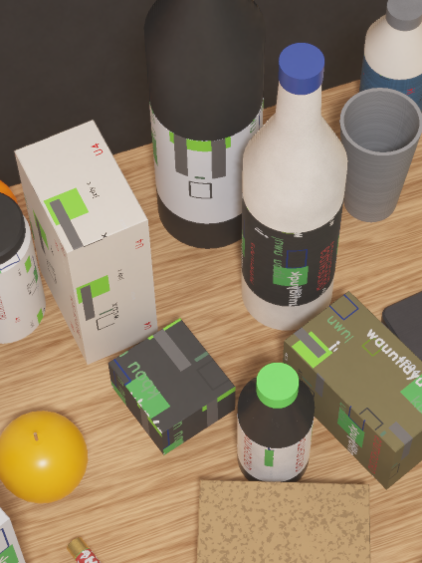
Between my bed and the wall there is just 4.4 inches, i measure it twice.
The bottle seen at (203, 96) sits 43.4 inches from the camera.
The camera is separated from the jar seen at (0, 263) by 44.8 inches.
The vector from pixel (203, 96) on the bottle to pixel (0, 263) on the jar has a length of 7.8 inches.
